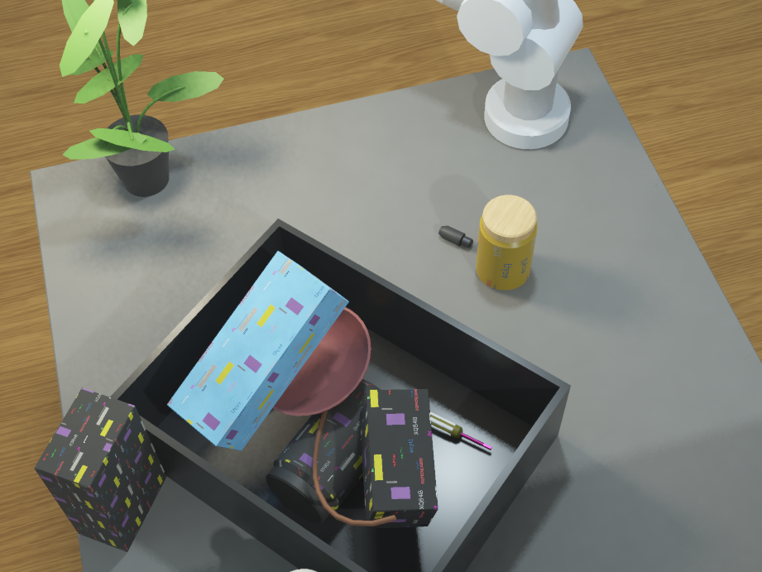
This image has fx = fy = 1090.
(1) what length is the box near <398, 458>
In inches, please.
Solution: approx. 5.5 inches
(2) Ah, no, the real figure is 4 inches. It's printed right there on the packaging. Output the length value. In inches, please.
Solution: 4 inches
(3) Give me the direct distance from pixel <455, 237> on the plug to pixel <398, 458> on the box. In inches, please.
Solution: approx. 11.6 inches
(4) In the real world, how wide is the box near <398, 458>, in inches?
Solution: approx. 2.1 inches
